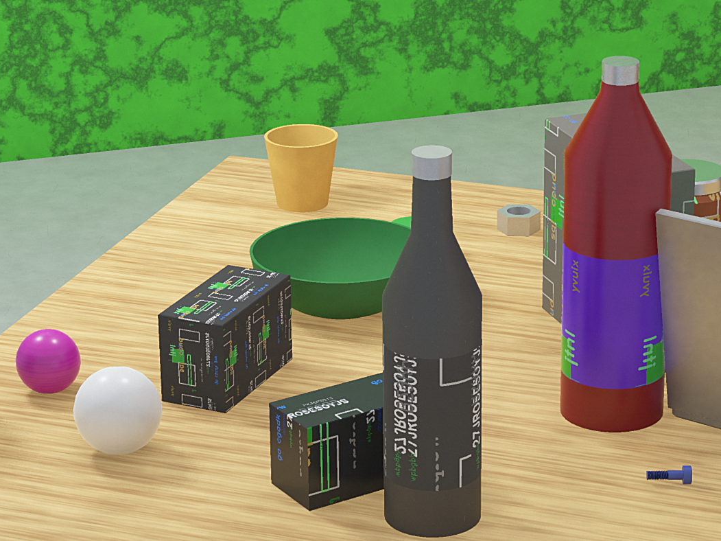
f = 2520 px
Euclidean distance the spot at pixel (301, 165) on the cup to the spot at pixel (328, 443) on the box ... 0.67 m
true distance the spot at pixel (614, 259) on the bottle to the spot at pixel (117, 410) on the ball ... 0.42 m
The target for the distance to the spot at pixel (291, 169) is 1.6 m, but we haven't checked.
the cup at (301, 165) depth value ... 2.6 m
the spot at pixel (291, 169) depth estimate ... 2.6 m
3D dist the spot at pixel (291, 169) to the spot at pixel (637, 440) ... 0.63 m
